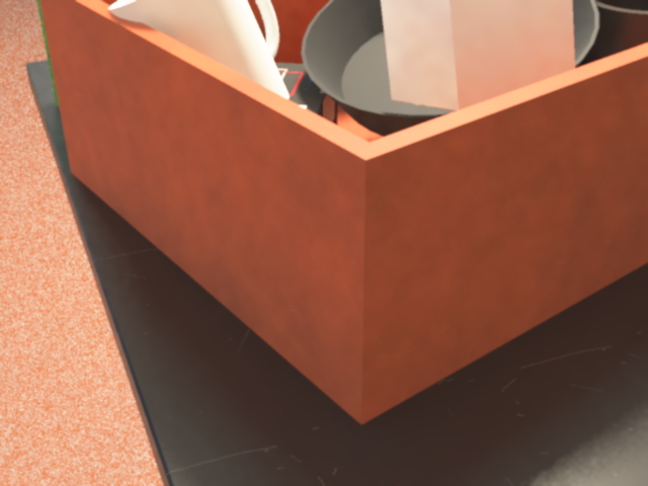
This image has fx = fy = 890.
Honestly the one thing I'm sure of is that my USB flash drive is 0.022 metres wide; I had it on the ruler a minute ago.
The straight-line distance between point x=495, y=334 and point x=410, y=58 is 0.206 metres.
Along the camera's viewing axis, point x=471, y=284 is 0.518 metres out.
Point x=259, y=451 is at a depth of 0.493 metres.
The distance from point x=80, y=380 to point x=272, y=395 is 1.123 metres.
